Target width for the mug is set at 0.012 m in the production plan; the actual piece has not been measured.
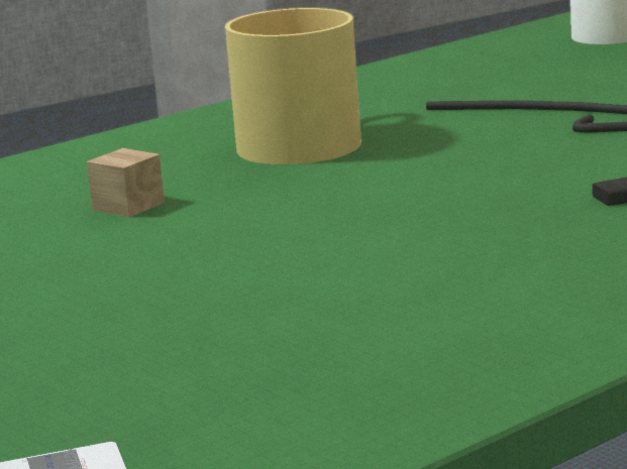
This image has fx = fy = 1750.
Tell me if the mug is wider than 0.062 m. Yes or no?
yes

